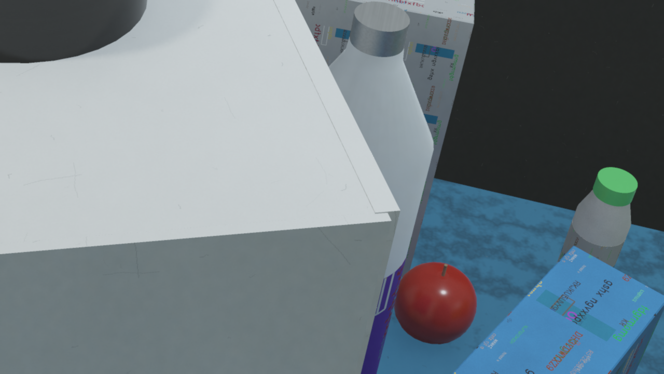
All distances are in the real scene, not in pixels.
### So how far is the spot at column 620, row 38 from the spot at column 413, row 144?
68.5cm

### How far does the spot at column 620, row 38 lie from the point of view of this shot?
128.2cm

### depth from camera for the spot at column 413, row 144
66.3cm

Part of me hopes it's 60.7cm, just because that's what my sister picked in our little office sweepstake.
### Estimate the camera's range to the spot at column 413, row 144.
66.3cm

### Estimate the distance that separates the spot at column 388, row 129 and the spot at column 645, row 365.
37.1cm

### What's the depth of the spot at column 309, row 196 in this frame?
34.8cm

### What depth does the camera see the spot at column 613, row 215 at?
89cm

